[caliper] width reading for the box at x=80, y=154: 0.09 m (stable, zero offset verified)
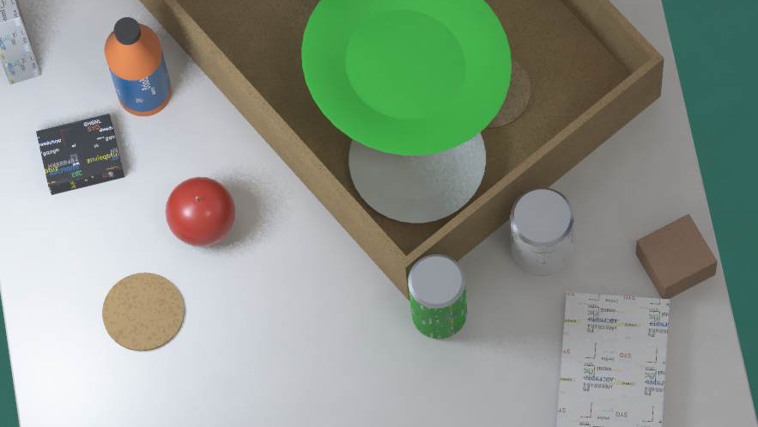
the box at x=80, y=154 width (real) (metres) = 0.09
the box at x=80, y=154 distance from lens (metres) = 4.05
